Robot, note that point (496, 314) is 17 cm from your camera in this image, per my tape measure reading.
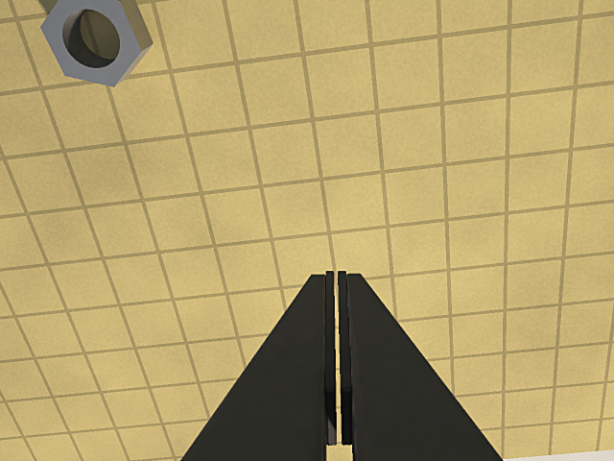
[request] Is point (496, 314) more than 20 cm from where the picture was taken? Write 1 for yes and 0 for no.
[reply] 0
